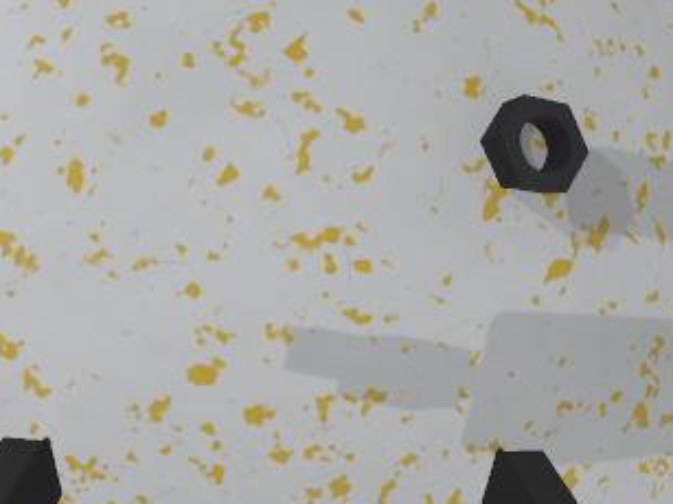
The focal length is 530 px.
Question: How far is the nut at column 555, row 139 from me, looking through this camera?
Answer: 18.5 centimetres.

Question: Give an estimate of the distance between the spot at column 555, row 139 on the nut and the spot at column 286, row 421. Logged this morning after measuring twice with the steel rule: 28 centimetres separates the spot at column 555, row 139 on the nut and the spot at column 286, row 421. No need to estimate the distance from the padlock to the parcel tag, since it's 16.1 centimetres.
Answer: 28 centimetres.

